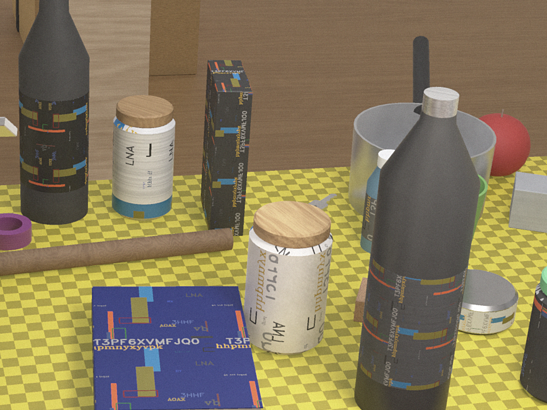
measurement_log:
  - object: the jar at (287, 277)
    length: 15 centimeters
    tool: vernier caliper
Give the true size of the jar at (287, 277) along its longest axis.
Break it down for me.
Actual span ≈ 15.0 cm, as given
Answer: 15.0 cm
